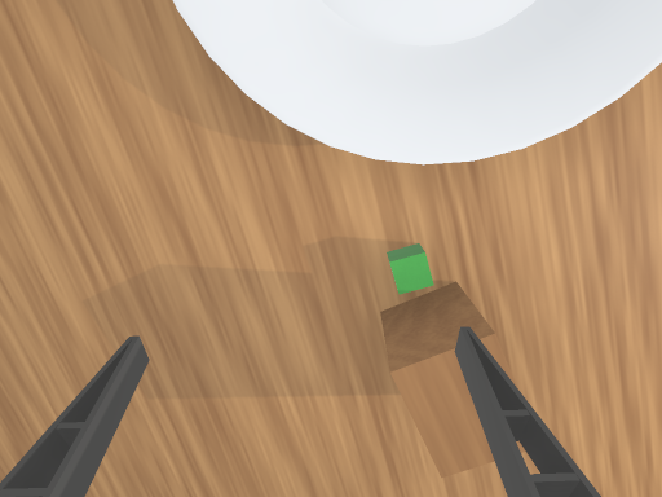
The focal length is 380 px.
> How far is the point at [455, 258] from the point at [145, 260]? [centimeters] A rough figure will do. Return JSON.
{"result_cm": 16}
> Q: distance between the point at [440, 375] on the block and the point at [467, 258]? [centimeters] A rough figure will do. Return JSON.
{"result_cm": 7}
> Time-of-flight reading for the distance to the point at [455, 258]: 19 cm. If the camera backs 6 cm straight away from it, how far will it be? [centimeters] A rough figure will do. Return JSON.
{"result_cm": 25}
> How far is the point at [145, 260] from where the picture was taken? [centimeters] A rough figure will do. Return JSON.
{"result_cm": 20}
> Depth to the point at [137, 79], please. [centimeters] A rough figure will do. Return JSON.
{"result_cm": 18}
